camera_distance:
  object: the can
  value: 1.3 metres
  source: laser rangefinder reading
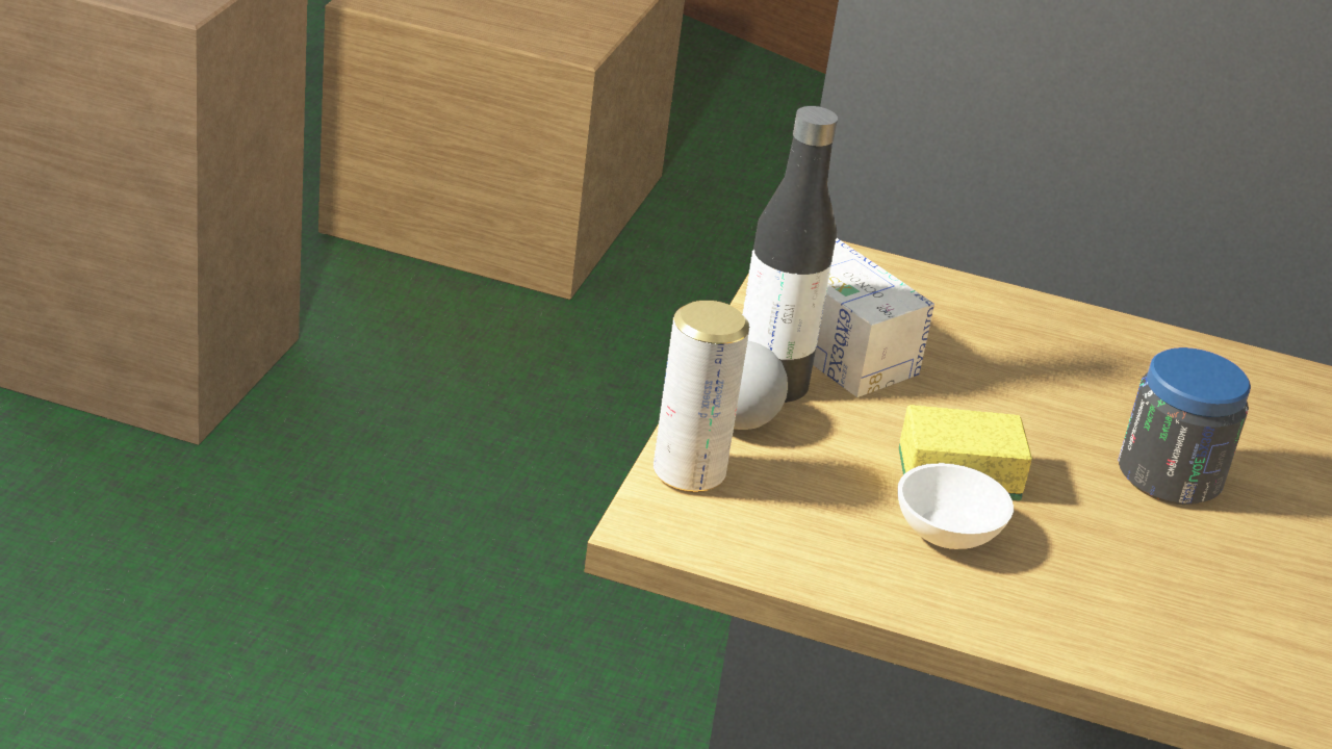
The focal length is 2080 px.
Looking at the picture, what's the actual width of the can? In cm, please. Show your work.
Distance = 130.0 cm (from the question)
Endpoints: (664, 390), (737, 402)
Size in the image = sqrt((737 - 664)**2 + (402 - 390)**2) = 74 px
Actual size = distance * size in the image / focal length = 130.0 * 74 / 2080 = 4.6 cm
